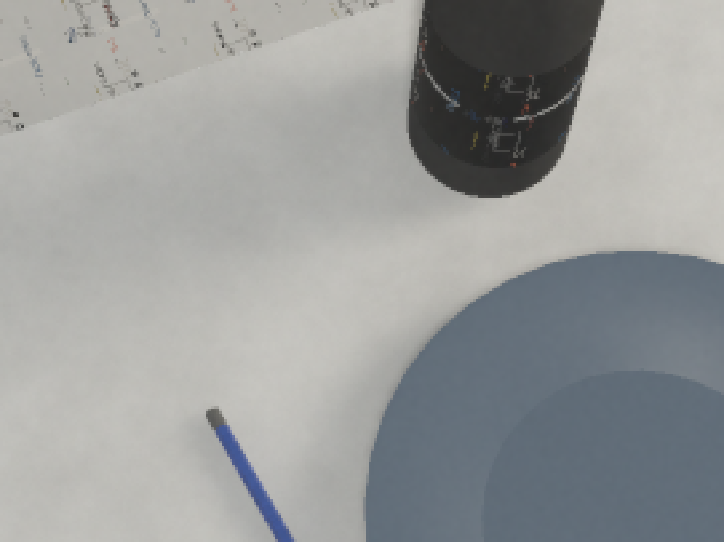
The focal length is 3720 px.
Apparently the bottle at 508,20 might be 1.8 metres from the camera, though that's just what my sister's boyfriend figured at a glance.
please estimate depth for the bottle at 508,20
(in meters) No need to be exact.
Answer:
Depth: 1.5 metres.
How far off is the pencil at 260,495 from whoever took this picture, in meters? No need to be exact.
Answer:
The depth is 1.7 metres.
